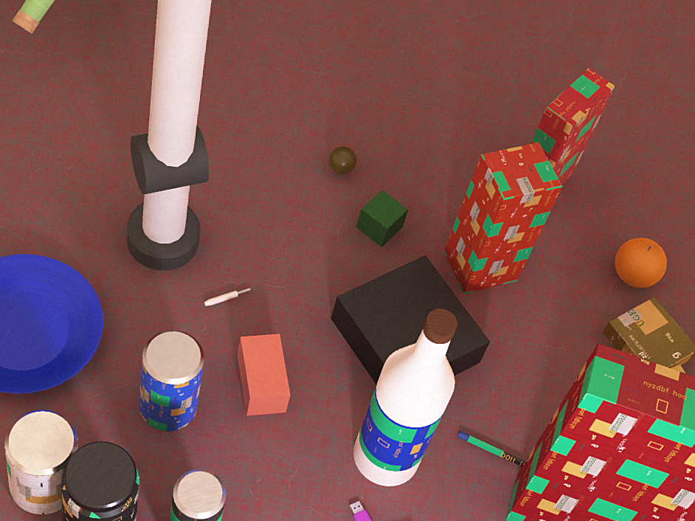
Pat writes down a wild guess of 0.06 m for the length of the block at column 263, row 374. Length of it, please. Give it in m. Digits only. 0.09
